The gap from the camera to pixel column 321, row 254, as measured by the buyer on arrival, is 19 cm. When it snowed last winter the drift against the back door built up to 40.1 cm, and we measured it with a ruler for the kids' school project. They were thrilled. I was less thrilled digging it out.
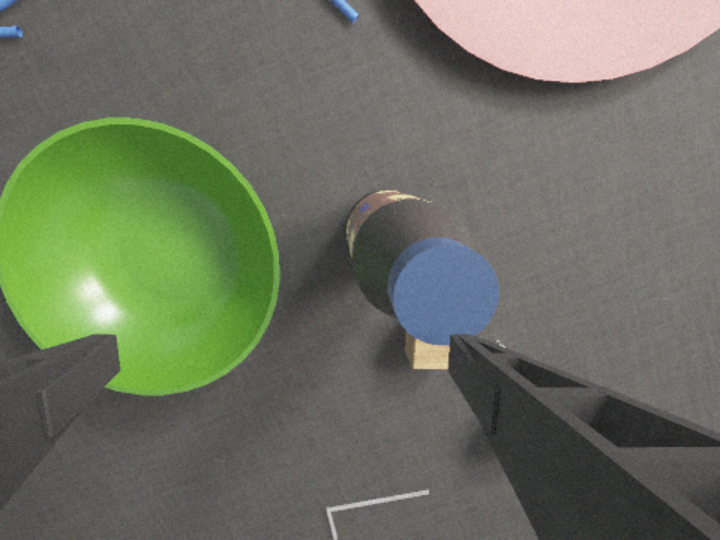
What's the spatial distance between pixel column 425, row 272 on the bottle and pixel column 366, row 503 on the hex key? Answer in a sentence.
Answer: I get 18.8 cm.
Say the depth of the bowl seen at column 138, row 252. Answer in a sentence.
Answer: The depth is 18.1 cm.
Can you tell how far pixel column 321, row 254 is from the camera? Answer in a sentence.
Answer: That's given as 19 cm.
